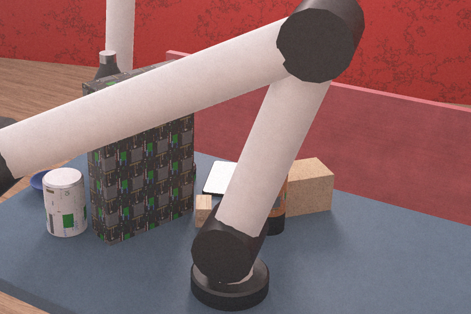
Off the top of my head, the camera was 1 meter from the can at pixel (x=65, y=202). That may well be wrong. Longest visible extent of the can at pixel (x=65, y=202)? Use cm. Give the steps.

Depth ≈ 125.7 cm
Endpoints: (62, 168), (67, 237)
Span in the image = √((67 − 62)² + (237 − 168)²) = 69 px
Focal length ≈ 700 px
Actual span = depth × span in the image ÷ focal length = 125.7 × 69 ÷ 700 = 12.4 cm
